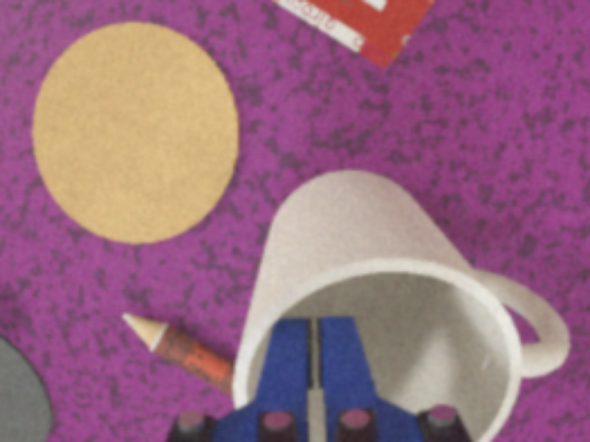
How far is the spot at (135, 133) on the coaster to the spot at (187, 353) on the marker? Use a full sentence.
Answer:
The direct distance between the spot at (135, 133) on the coaster and the spot at (187, 353) on the marker works out to 4.1 inches.
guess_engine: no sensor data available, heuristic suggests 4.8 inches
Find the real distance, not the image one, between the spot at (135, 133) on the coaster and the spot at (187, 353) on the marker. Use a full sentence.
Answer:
A straight line from the spot at (135, 133) on the coaster to the spot at (187, 353) on the marker would be 4.1 inches long.
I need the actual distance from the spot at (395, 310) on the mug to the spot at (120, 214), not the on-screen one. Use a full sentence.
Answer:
Measured point to point, the spot at (395, 310) on the mug and the spot at (120, 214) are 5.3 inches apart.
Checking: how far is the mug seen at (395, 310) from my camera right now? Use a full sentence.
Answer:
Seen from the camera, the mug seen at (395, 310) lies at a depth of 8.7 inches.
